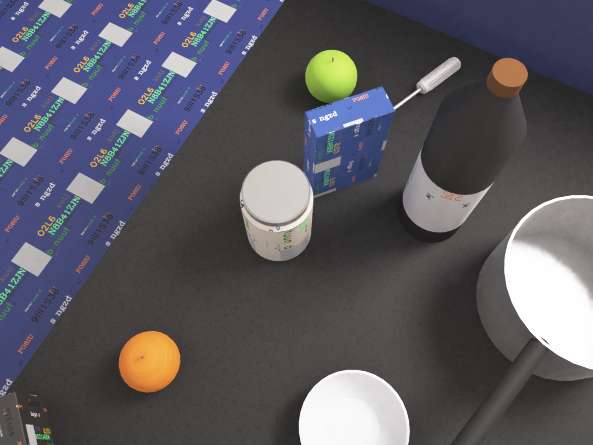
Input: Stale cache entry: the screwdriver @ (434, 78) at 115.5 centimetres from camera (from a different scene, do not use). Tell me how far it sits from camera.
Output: 82.5 centimetres
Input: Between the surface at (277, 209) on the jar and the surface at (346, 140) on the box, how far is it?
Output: 11.8 centimetres
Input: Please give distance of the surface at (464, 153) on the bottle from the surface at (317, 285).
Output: 27.9 centimetres
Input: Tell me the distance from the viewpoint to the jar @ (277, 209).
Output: 62.3 centimetres
